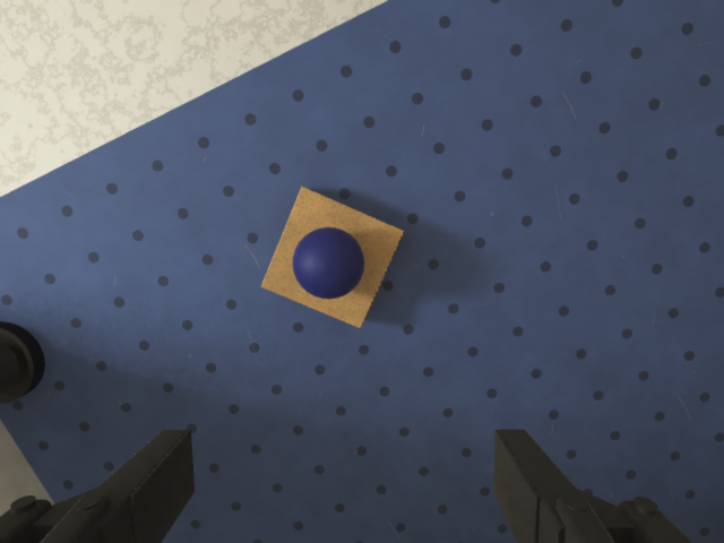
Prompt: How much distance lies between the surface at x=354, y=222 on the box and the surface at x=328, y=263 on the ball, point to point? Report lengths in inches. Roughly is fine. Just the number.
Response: 3

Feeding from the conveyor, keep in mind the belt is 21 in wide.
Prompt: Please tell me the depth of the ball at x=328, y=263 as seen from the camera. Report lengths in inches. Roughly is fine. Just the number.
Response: 14

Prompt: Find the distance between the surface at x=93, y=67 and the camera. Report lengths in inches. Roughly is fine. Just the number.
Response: 48

